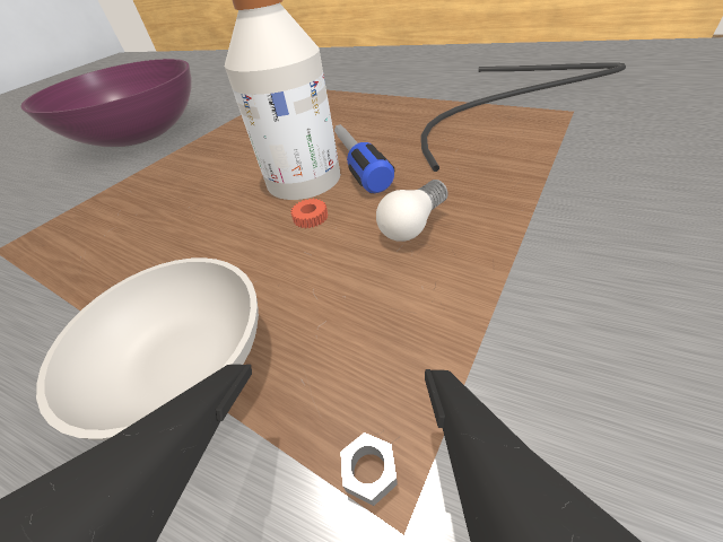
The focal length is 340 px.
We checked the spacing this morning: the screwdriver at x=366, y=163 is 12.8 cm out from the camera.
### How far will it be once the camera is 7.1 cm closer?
5.7 cm

